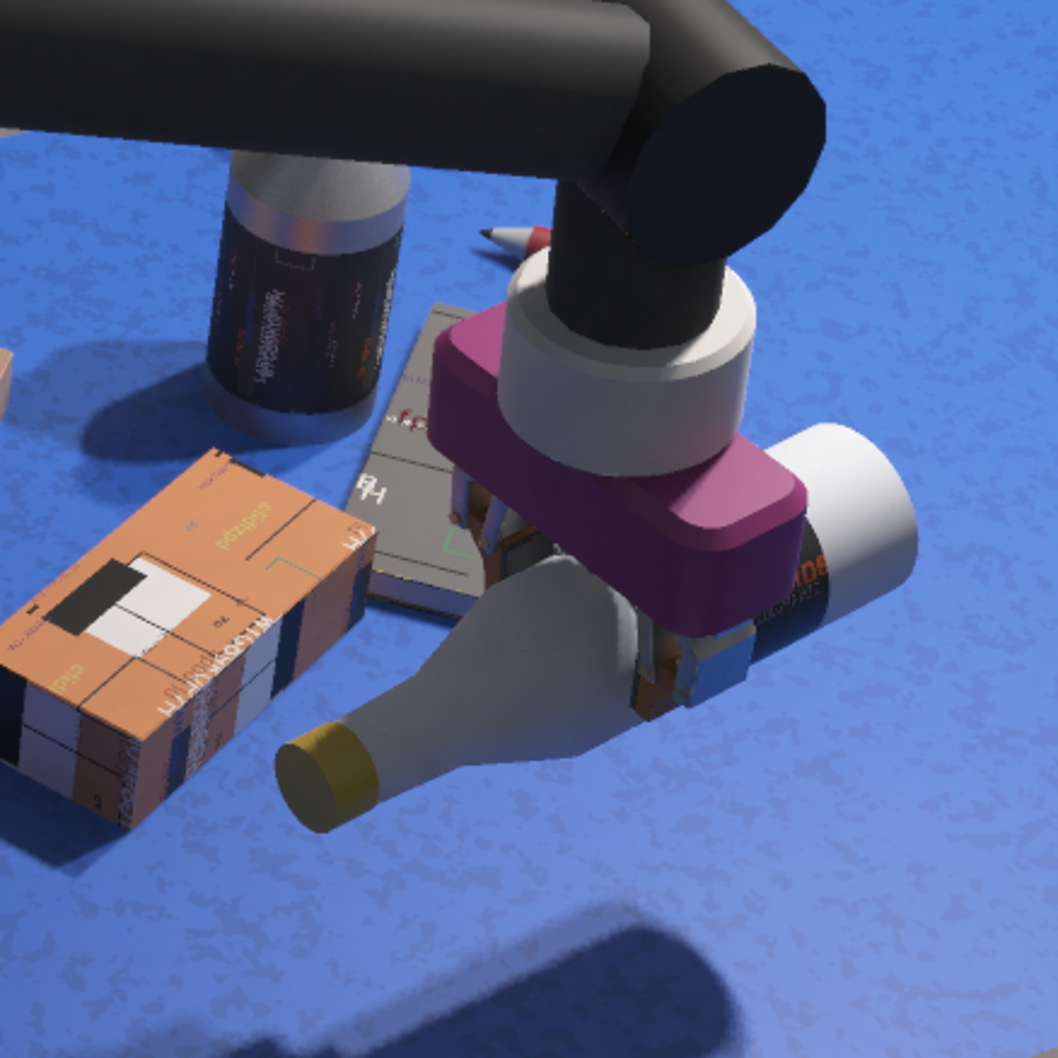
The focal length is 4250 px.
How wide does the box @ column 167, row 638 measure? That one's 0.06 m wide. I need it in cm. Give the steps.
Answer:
Real size ≈ 6.0 cm (given)
So the width is 6.0 cm.
